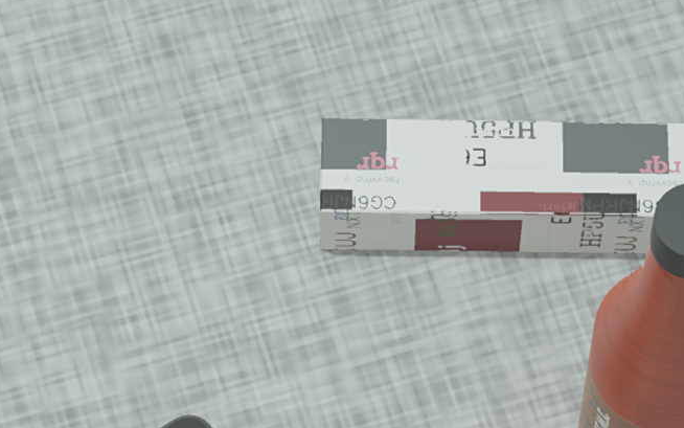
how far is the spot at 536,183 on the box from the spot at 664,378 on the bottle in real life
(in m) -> 0.19
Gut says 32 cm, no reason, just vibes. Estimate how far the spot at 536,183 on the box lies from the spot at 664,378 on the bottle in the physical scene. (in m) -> 0.19
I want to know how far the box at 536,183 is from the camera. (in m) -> 1.39
